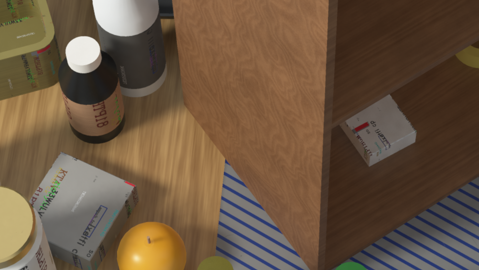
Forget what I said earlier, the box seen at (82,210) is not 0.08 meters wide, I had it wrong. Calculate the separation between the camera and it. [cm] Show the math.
Real size ≈ 8.3 cm
Edge pixels: (39, 186), (117, 234)
Apparent size = √((117 − 39)² + (234 − 186)²) = 92 px
Focal length ≈ 1550 px
Depth = focal length × real size / apparent size = 1550 × 8.3 / 92 = 139.8 cm
